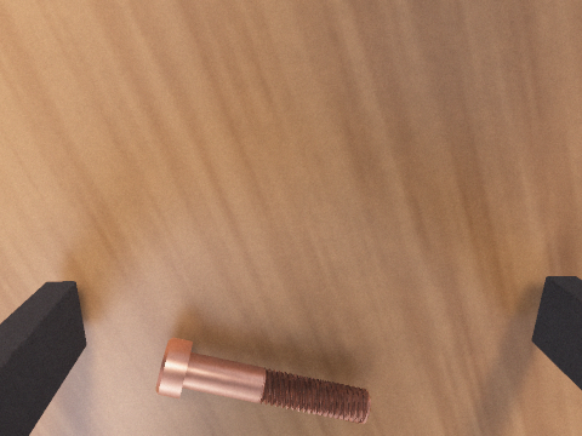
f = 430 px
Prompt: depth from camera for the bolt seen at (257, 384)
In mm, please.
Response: Depth: 94 mm.

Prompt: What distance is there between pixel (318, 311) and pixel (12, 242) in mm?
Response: Approximately 69 mm.

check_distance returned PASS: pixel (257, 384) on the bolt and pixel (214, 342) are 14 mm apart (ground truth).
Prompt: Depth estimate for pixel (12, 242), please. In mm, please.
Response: It's 85 mm away.

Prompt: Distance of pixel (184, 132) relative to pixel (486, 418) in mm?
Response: 100 mm

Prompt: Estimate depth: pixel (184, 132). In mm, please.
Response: Depth: 80 mm.

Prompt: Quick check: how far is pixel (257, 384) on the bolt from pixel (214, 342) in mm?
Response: It's 14 mm.

